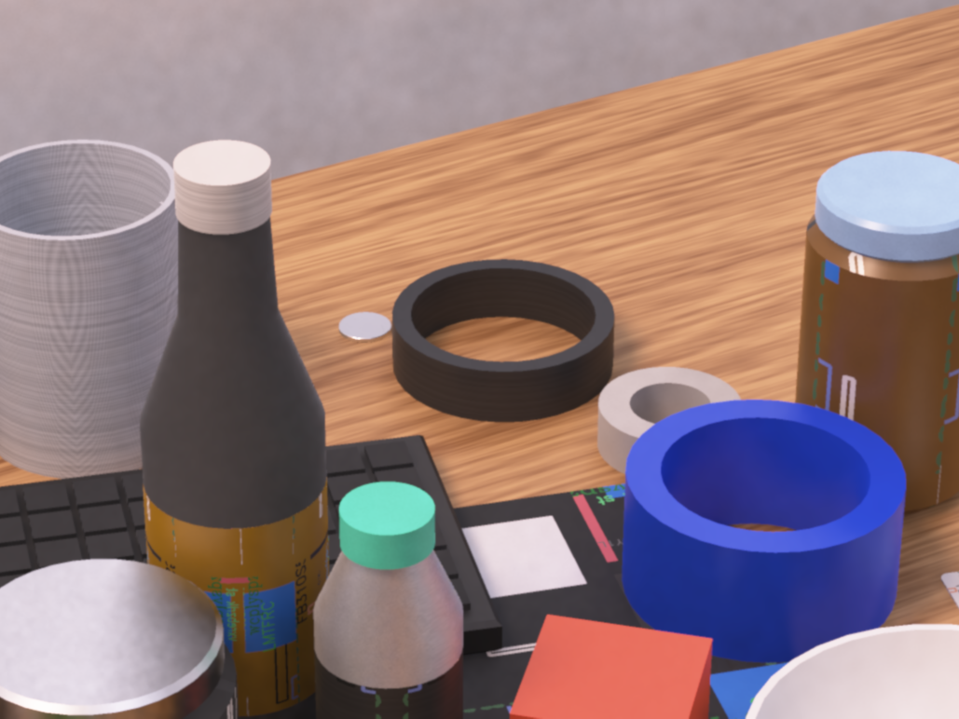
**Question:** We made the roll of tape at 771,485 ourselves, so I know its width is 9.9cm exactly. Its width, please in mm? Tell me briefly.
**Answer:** The span of the roll of tape at 771,485 from edge to edge is 99 millimeters.

